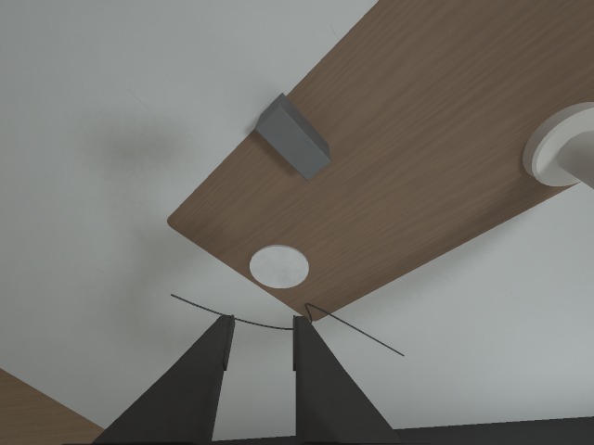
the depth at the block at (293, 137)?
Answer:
27.9 cm
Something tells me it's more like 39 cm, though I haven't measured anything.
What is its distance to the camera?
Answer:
27.9 cm
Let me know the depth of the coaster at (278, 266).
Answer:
44.8 cm
